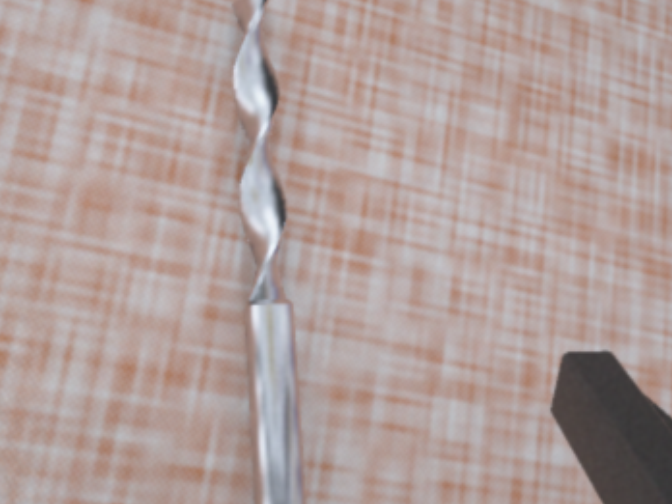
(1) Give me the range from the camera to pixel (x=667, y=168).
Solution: 16.4 cm
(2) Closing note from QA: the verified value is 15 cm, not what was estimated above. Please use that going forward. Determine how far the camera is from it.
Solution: 15 cm
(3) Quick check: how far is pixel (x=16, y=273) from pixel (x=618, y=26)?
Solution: 11.9 cm
